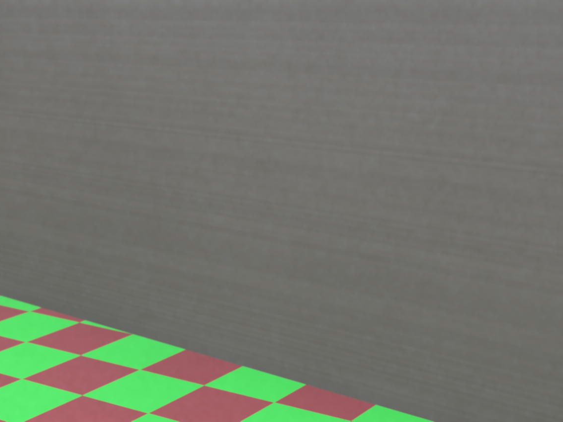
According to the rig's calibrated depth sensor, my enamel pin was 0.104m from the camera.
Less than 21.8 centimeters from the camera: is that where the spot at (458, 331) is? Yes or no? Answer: yes
